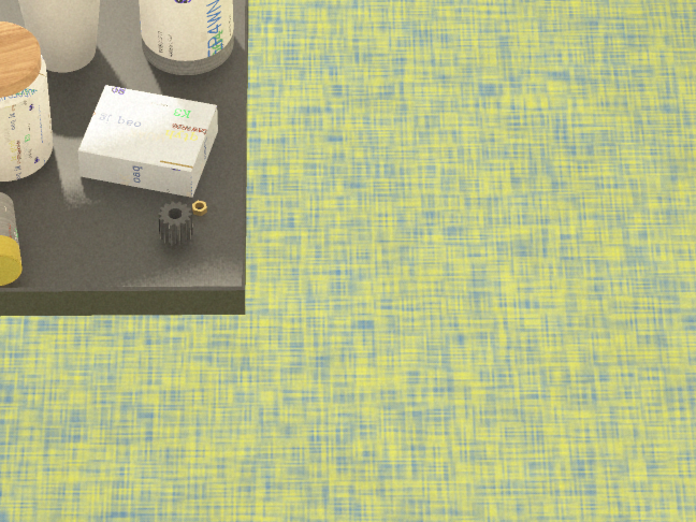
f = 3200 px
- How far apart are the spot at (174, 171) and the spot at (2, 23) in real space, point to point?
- Approx. 16 cm.
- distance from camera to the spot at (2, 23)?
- Approx. 225 cm.
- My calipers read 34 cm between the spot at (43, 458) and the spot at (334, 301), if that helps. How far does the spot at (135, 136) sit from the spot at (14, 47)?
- Approx. 11 cm.
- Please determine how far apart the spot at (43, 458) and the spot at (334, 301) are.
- 34 cm.
